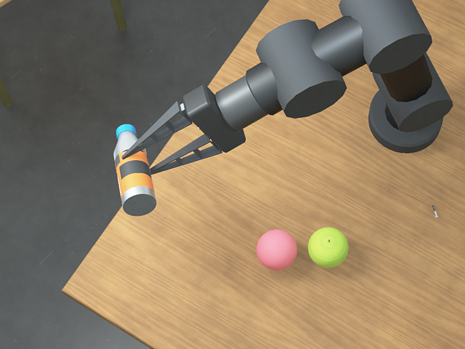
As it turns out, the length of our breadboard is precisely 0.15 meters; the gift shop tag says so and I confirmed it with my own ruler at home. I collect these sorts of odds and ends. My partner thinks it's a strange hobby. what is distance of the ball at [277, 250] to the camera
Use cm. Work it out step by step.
True size ≈ 6.4 cm
Edge pixels: (262, 235), (290, 264)
Apparent size = √((290 − 262)² + (264 − 235)²) = 40 px
Focal length ≈ 1080 px
Distance from the camera = focal length × true size ÷ apparent size = 1080 × 6.4 ÷ 40 = 172.8 cm
